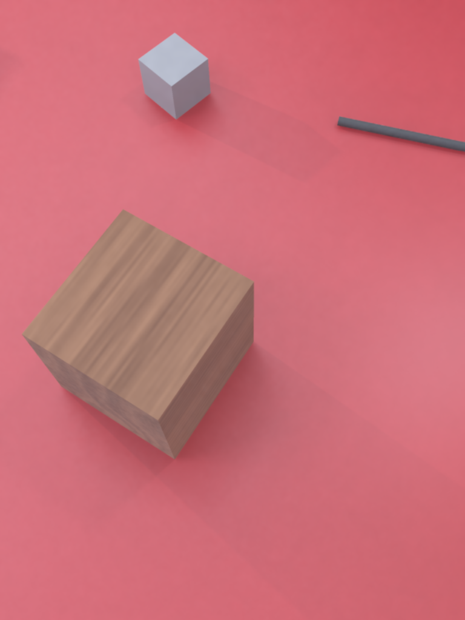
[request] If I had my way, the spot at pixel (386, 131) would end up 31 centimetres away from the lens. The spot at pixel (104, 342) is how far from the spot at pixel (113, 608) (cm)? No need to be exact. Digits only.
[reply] 10
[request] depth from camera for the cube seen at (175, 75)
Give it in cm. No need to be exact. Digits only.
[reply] 34
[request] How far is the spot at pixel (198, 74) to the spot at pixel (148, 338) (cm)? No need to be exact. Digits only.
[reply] 16
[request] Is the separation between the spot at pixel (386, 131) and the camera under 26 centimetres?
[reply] No.
